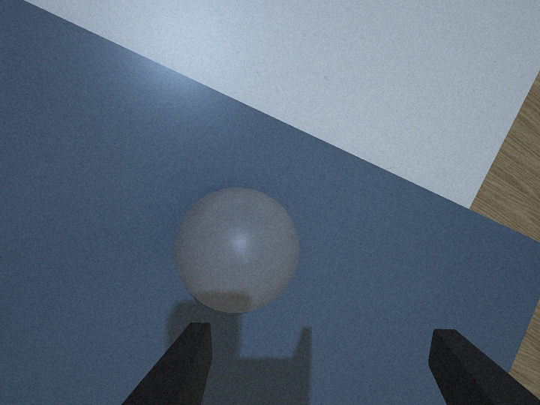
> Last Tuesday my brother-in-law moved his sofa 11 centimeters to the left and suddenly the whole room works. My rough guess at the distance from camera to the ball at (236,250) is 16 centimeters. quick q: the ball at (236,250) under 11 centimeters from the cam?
No
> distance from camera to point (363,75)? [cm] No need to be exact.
About 22 centimeters
